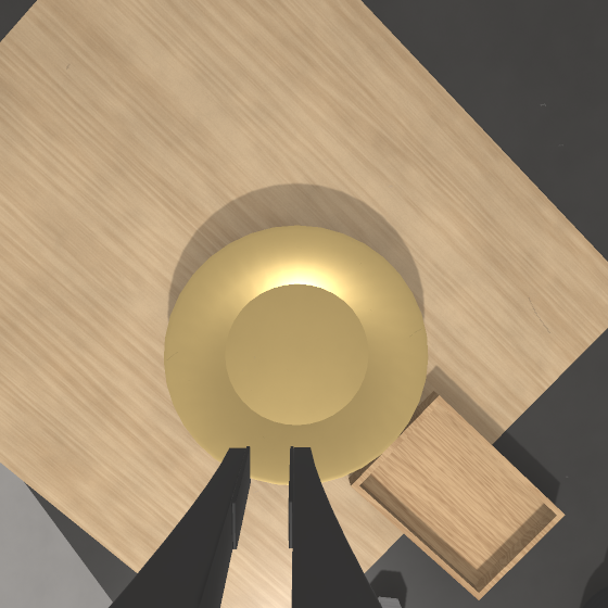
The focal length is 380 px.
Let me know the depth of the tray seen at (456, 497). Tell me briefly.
About 28.3 cm.

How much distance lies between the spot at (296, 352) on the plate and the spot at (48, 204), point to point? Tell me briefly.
Close to 19.6 cm.

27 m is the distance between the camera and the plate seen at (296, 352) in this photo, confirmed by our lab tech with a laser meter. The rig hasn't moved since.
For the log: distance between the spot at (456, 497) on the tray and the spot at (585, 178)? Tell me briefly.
Roughly 24.9 cm in a straight line.

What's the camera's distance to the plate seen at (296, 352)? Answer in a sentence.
27 m can't be right. It looks like about 26.7 cm.

